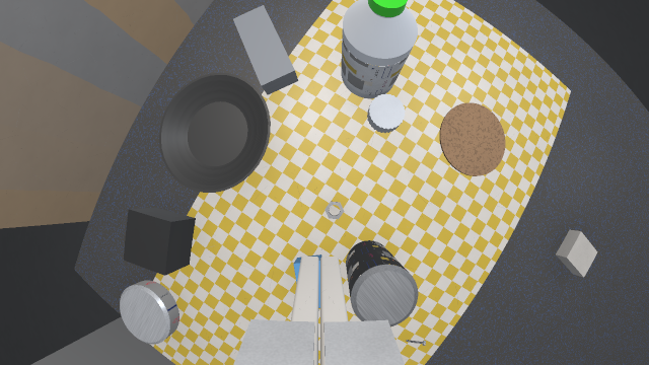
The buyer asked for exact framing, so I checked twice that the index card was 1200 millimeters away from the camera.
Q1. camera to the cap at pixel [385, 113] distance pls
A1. 335 millimeters

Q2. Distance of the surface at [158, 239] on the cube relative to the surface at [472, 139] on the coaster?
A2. 387 millimeters

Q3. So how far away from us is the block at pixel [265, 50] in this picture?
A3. 332 millimeters

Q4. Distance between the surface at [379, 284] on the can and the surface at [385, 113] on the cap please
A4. 196 millimeters

